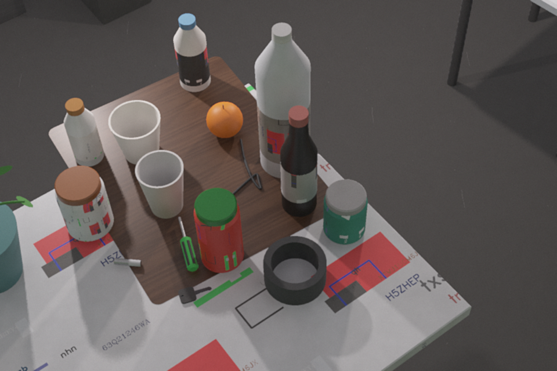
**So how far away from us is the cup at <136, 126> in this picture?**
1.6 m

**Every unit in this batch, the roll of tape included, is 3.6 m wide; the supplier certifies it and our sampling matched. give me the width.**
That 3.6 m doesn't fit this picture. I'd estimate 0.1 m.

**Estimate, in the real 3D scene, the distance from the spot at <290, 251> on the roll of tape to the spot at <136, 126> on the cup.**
0.38 m

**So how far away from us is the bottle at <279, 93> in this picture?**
1.39 m

